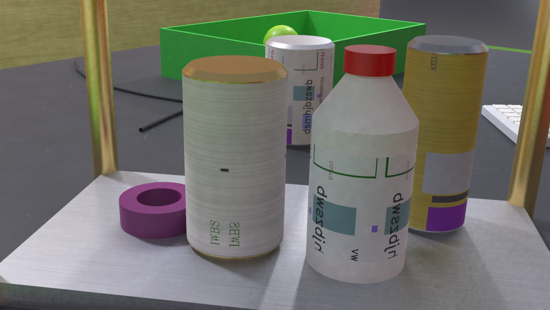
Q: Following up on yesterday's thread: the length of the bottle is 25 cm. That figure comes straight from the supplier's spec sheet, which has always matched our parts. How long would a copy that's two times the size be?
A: 50 cm
